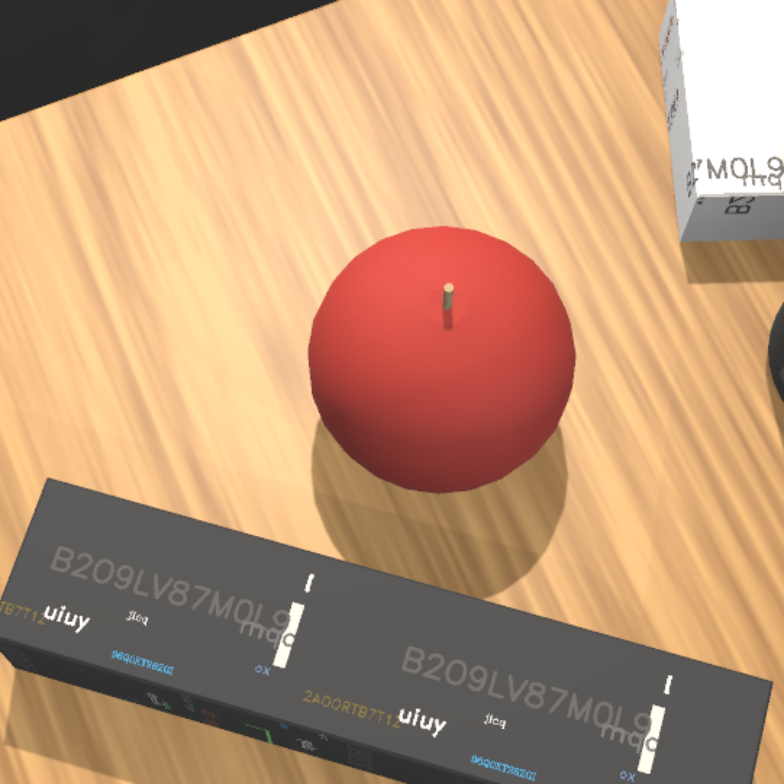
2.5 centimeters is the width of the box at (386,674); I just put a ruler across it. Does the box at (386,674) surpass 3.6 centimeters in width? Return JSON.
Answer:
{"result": false}
